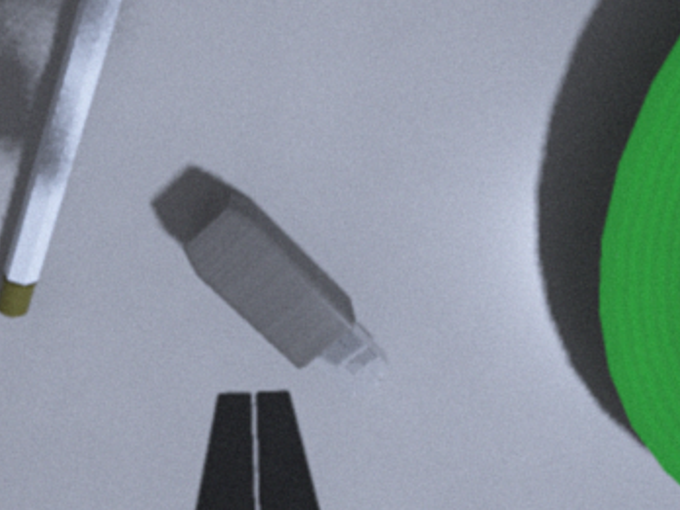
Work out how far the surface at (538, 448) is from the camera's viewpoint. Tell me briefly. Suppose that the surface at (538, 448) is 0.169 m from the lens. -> The depth is 0.169 m.
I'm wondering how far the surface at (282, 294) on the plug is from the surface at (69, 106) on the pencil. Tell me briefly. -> I get 0.051 m.
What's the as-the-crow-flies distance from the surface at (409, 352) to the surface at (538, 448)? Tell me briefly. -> 0.04 m
